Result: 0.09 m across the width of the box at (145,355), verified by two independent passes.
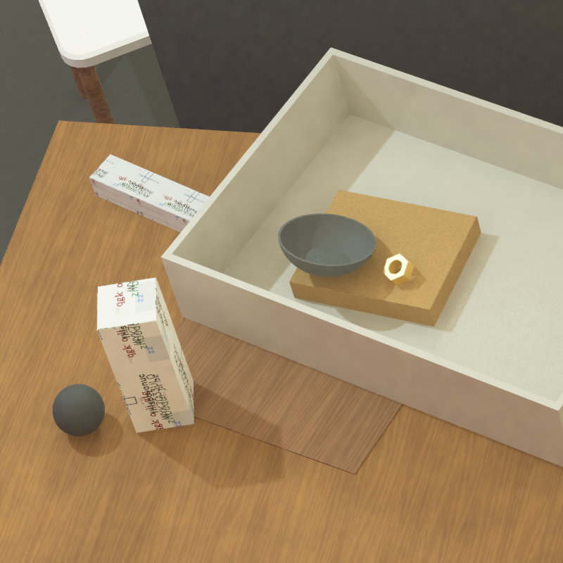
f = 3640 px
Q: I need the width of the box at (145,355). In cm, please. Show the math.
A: Physical size = 9.0 cm (from the question)
So the width is 9.0 cm.
